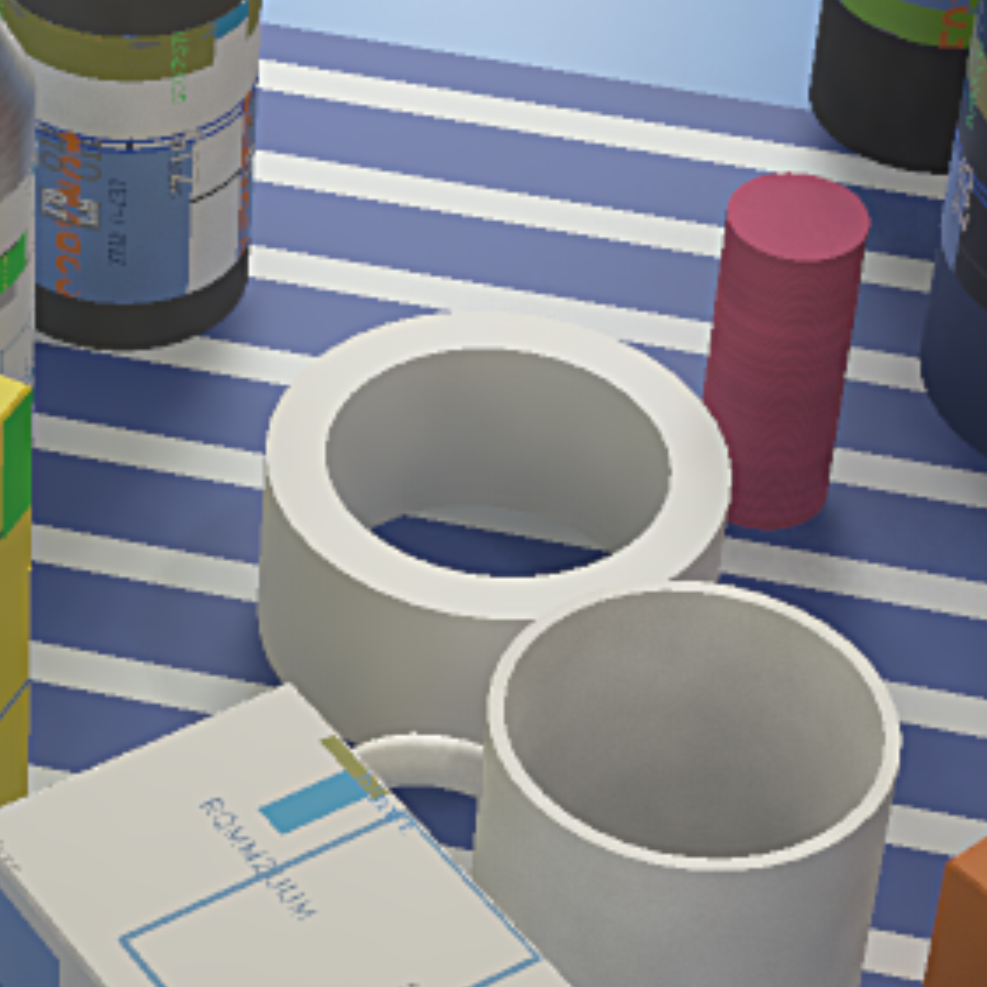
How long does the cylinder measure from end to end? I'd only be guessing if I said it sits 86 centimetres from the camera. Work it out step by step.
Depth: about 107.2 cm
Endpoints: (756, 528), (803, 174)
Size in the image = sqrt((803 - 756)^2 + (528 - 174)^2) = 357 px
Focal length: about 4710 px
Real size = depth * size in the image / focal length = 107.2 * 357 / 4710 = 8.1 cm
